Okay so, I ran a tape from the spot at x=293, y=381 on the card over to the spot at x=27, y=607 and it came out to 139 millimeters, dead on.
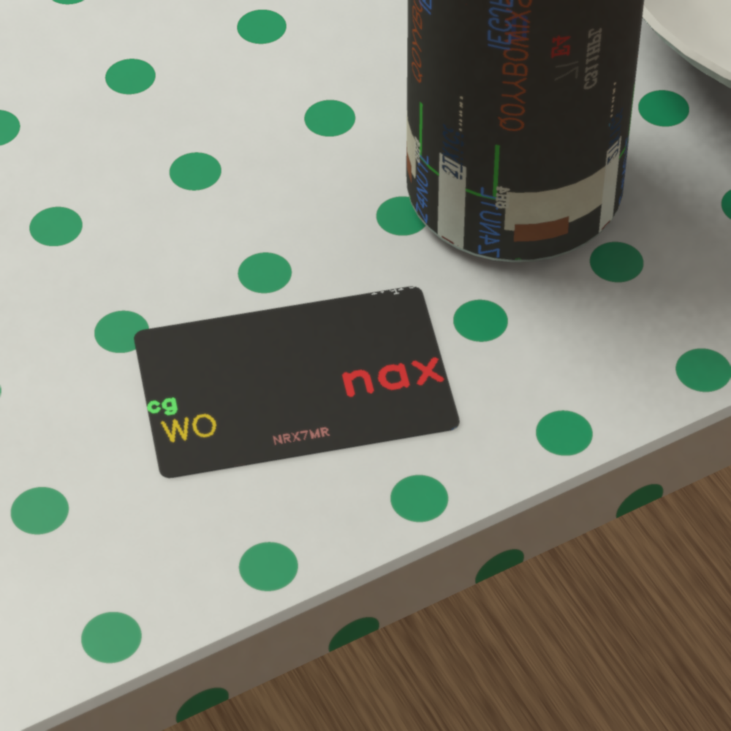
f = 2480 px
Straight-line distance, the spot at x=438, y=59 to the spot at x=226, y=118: 152 millimeters.
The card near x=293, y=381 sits 960 millimeters from the camera.
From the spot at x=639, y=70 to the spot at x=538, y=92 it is 161 millimeters.
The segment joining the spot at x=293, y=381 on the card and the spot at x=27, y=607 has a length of 139 millimeters.
